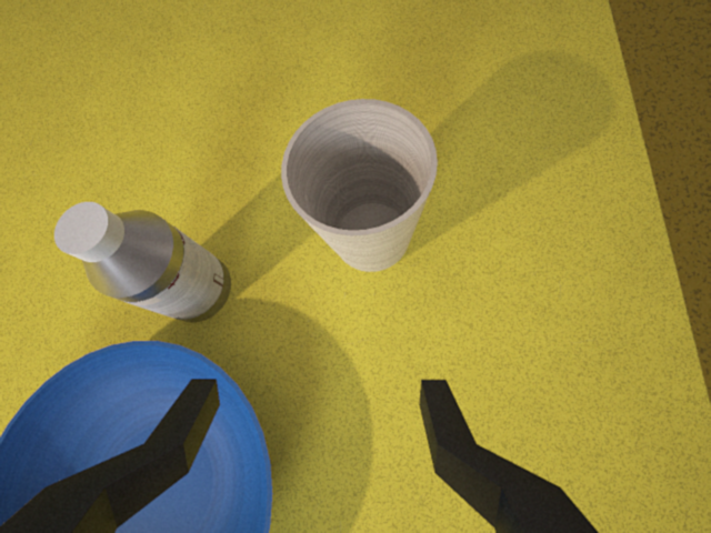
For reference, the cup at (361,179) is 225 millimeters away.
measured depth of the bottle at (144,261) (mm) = 173
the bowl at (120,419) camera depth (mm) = 221
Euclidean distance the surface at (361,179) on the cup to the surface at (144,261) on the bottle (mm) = 120
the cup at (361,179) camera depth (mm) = 225
